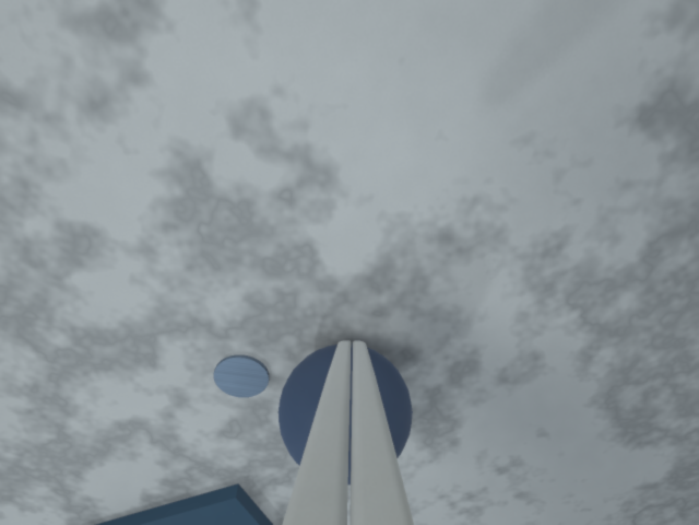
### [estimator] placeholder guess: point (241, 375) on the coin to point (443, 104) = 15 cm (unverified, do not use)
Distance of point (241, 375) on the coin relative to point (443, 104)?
14.3 cm

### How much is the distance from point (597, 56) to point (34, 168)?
19.2 cm

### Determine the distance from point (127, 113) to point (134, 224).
4.1 cm

